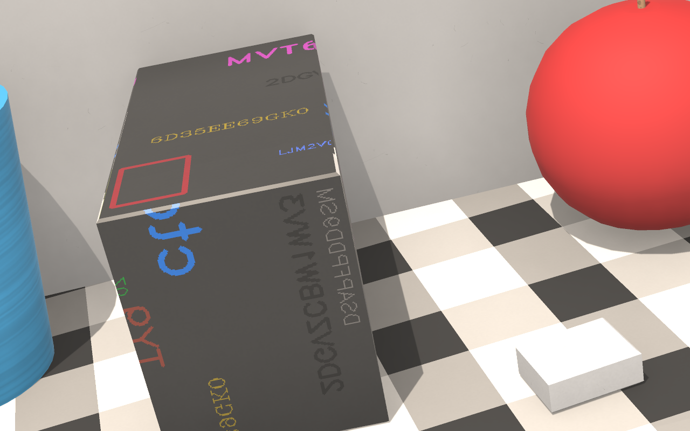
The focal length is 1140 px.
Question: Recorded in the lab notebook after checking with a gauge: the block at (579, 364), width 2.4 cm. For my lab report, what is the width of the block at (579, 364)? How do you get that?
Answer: Physical size ~ 2.4 cm (as stated)
There's nothing to calculate: the width is 2.4 cm.
